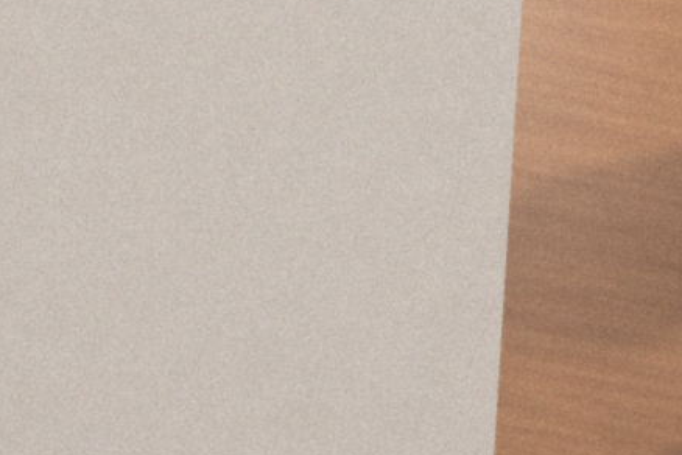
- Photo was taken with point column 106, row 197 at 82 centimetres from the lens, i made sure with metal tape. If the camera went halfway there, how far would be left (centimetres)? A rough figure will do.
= 41
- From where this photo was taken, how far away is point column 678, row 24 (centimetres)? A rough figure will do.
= 144
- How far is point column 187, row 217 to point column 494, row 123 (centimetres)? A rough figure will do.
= 8
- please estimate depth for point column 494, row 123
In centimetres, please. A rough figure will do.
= 80
